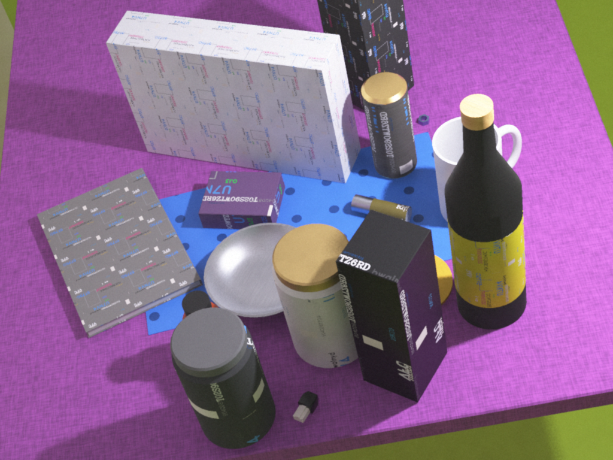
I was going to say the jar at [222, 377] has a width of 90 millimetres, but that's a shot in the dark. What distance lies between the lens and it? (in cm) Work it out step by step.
Physical size: about 7.9 cm
Opposite edges: (185, 391), (260, 365)
Size in pixels = sqrt((260 - 185)^2 + (391 - 365)^2) = 79 px
Focal length: about 1180 px
Distance = focal length * physical size / size in pixels = 1180 * 7.9 / 79 = 118.0 cm
